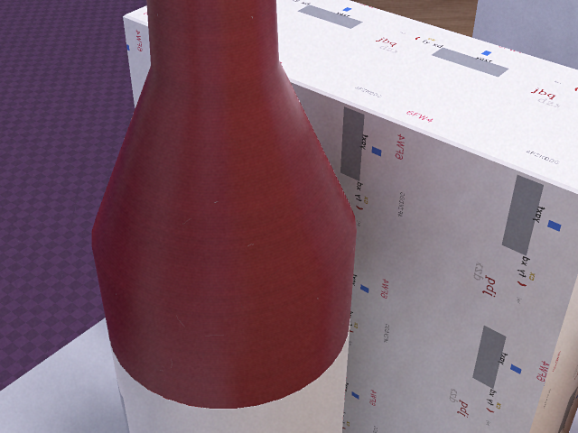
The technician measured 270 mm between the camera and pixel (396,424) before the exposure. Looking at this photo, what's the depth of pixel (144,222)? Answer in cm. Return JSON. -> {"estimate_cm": 17.9}
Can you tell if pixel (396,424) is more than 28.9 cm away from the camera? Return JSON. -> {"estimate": false}
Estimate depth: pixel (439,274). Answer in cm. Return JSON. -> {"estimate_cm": 22.3}
